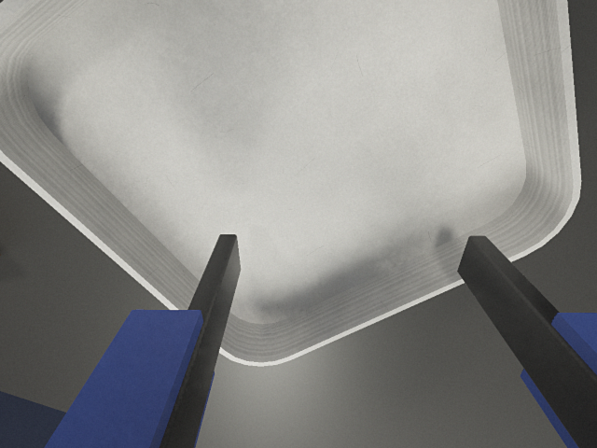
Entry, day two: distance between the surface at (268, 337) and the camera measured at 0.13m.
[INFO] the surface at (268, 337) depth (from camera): 0.13m
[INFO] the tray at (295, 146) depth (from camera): 0.1m
